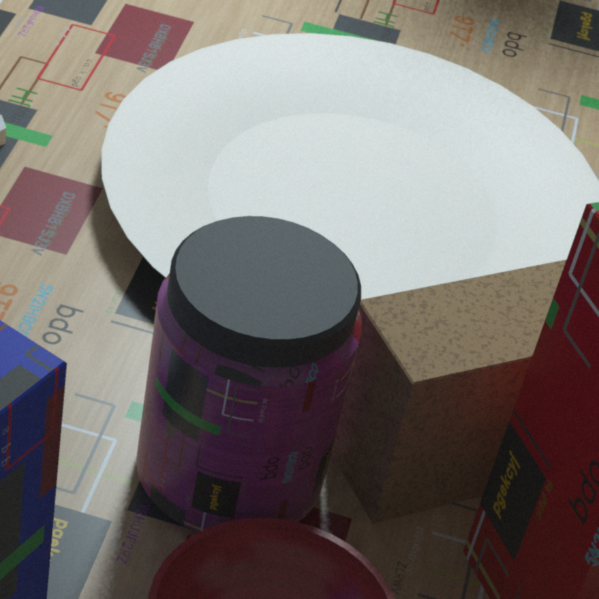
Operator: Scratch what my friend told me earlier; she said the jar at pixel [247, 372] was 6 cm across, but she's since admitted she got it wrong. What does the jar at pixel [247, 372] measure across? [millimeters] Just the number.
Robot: 79
